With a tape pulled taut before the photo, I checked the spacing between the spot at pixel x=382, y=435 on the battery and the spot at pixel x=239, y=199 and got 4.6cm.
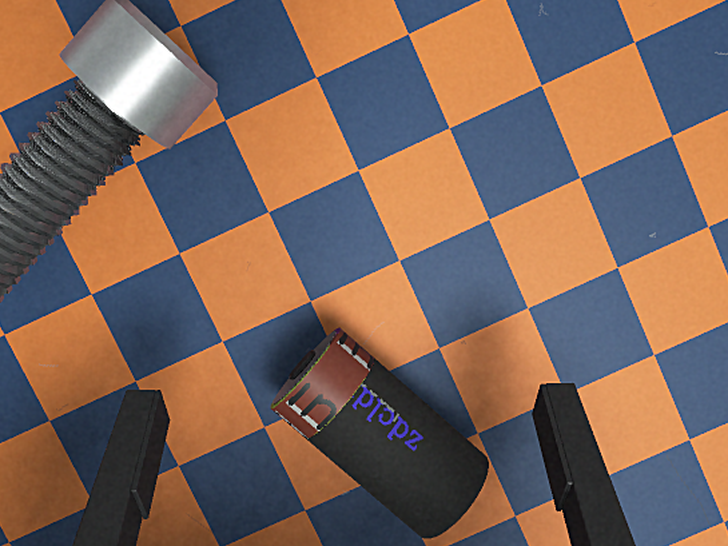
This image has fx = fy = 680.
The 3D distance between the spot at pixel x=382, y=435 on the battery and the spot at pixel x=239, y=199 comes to 4.6cm.
